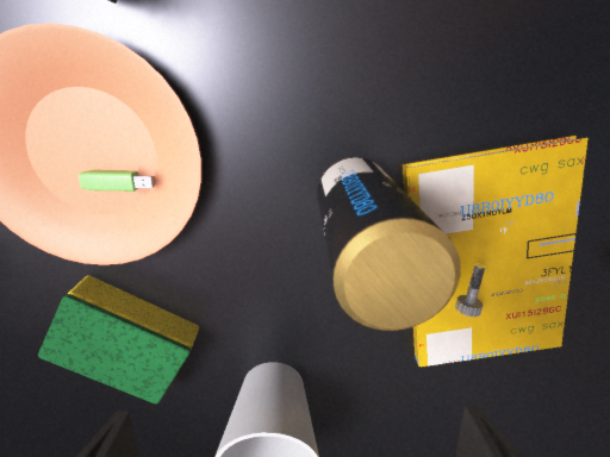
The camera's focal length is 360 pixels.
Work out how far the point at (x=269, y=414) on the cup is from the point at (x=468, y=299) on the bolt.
They're about 17.5 cm apart.

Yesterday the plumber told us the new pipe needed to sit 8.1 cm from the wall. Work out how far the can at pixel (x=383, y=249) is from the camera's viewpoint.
Roughly 14.1 cm.

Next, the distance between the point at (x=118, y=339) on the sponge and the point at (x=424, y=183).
Roughly 25.7 cm in a straight line.

